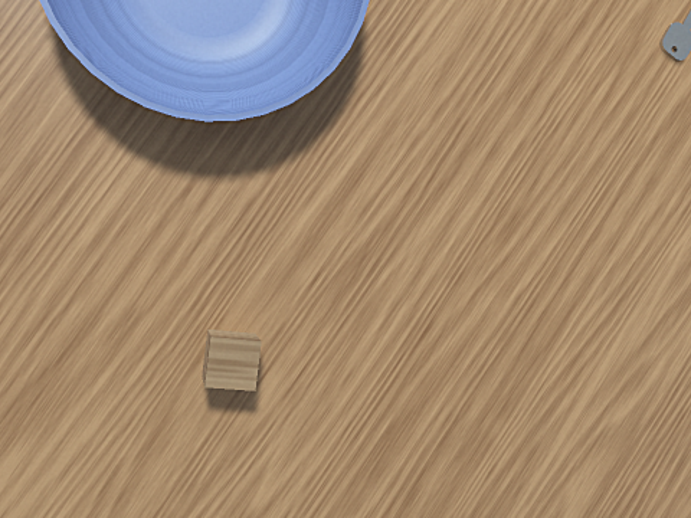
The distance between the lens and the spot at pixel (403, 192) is 16.4 inches.
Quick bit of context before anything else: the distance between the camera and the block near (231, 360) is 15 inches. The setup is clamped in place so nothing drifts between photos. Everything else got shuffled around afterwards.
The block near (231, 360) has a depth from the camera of 15 inches.
